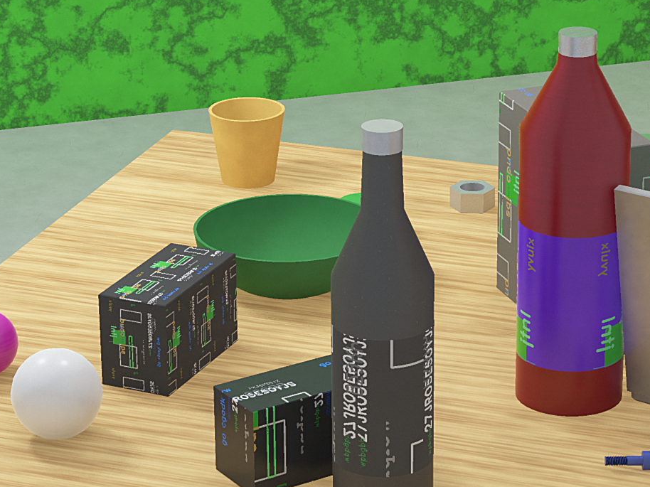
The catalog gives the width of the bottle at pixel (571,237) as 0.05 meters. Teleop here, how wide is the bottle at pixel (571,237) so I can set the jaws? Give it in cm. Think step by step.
Physical size ≈ 5.0 cm (given)
No estimate is needed, so the answer is 5.0 cm.
